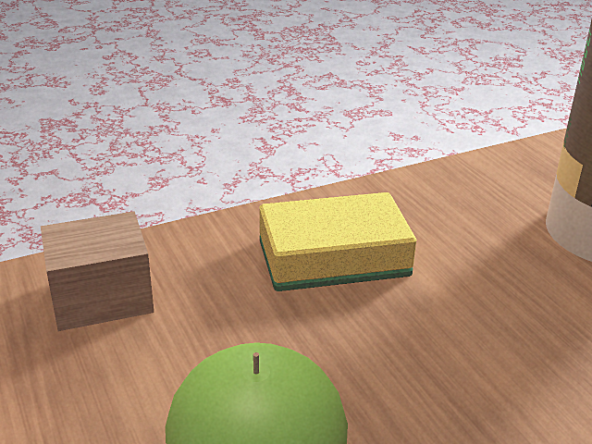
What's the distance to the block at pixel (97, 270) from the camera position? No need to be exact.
46 cm.
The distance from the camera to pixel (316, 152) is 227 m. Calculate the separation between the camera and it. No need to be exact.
I think there's been a mix-up: it looks like 227 cm, not 227 m.
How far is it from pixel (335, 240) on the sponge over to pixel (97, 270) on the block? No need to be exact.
15 cm.
